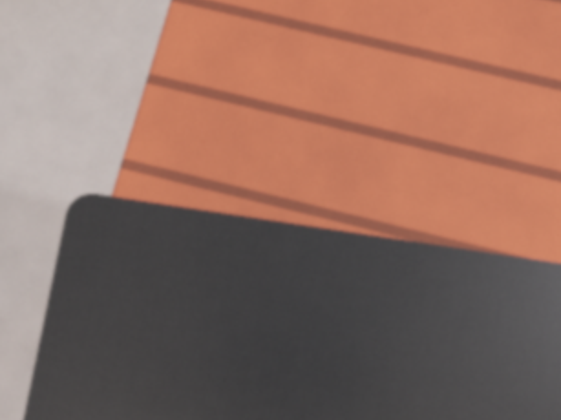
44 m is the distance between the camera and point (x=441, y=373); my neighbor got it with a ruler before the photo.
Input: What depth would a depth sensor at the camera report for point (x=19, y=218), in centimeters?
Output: 128 centimetres
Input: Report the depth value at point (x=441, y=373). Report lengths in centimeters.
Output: It looks closer to 44 centimetres, so I'd double-check that 44 m.
